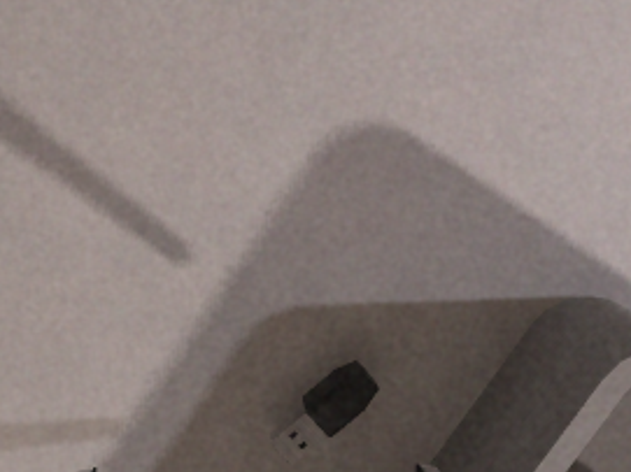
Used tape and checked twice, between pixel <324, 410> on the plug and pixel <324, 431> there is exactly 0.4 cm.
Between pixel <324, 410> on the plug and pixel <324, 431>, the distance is 0.4 cm.
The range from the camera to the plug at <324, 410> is 14.2 cm.
